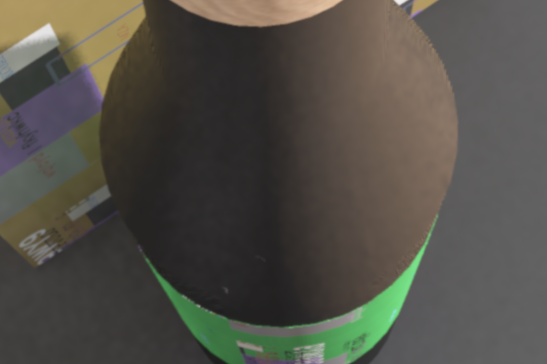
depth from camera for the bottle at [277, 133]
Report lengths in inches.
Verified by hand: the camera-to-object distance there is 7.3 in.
7.3 in
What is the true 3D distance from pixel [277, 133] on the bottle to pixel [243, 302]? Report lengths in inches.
Approximately 2.2 in
